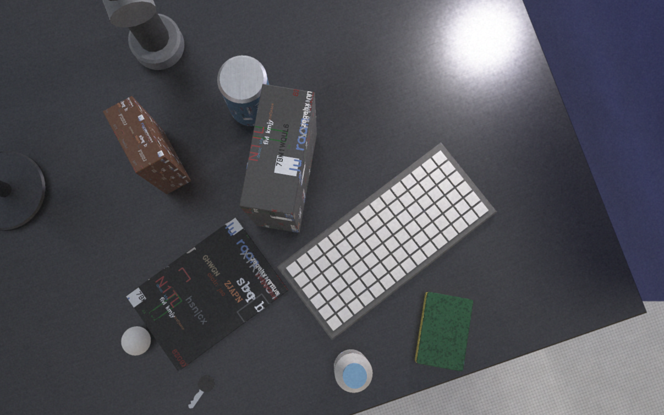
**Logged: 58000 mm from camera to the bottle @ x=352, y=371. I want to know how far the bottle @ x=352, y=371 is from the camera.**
I think there's been a mix-up: it looks like 827 mm, not 58000 mm.

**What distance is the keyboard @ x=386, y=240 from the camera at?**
Approximately 959 mm.

